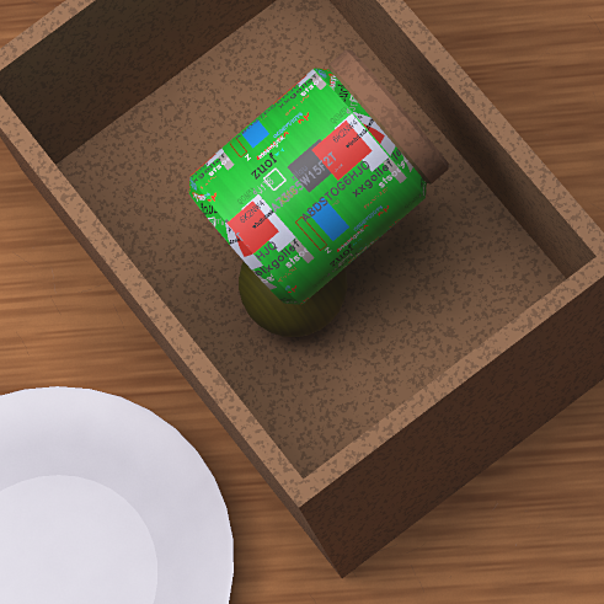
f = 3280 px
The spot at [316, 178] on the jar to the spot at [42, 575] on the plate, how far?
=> ~0.27 m
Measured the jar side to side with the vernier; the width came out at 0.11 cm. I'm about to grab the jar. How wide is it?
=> It looks closer to 0.11 m, so I'd double-check that 0.11 cm.
